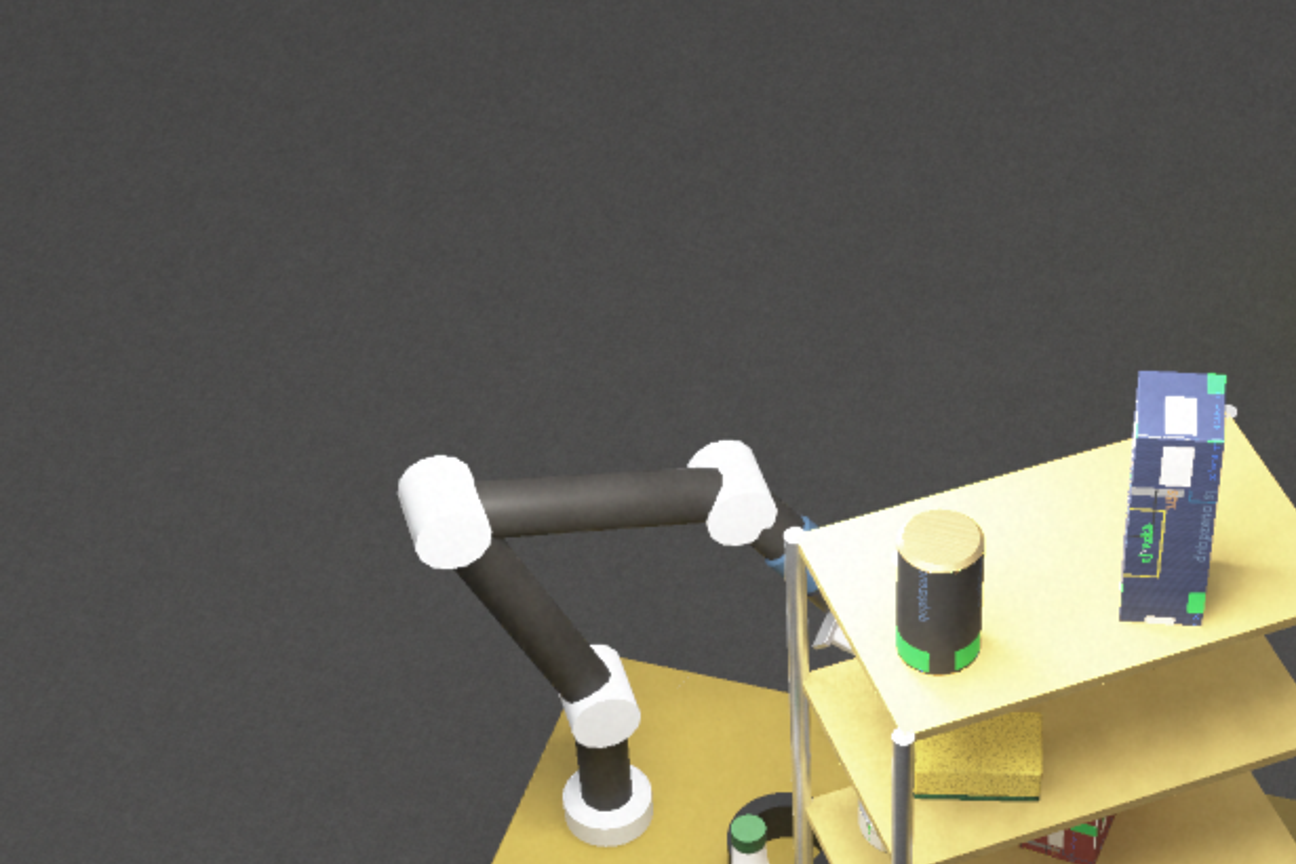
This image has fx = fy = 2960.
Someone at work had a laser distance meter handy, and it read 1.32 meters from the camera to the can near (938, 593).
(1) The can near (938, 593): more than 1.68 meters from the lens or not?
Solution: No
